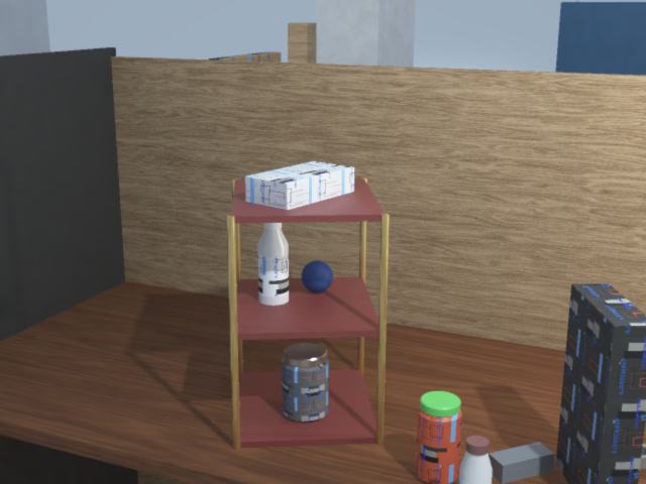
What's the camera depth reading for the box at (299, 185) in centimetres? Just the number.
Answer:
130.9
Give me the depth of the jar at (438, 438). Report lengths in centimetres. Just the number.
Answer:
123.4
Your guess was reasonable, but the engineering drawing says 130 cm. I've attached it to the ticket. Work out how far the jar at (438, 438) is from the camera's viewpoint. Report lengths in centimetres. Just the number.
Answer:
130
